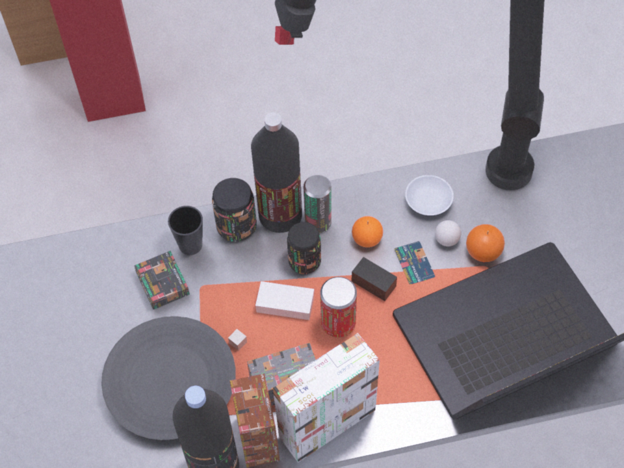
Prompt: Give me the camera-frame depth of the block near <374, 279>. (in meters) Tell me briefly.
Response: Somewhere near 2.08 meters.

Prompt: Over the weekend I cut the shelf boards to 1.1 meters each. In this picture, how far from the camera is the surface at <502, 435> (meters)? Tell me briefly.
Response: That's 2.85 meters.

